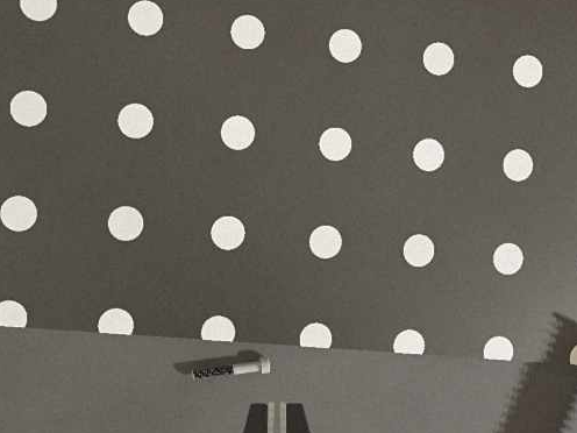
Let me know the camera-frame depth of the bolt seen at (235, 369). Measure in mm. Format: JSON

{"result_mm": 198}

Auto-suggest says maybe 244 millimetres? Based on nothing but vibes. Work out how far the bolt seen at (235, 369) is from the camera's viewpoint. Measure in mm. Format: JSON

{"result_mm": 198}

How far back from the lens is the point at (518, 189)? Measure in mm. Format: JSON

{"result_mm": 213}

